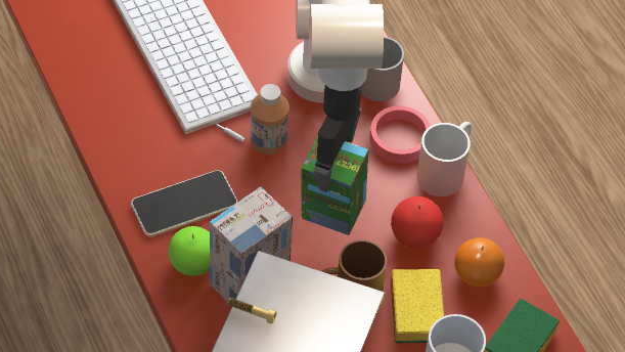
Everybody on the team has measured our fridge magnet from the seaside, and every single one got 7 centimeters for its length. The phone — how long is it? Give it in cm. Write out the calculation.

Distance from the camera ≈ 275.9 cm
Edge pixels: (138, 219), (230, 187)
Apparent size = √((230 - 138)² + (219 - 187)²) = 97 px
Focal length ≈ 1850 px
Real size = distance from the camera · apparent size / focal length = 275.9 · 97 / 1850 = 14.5 cm
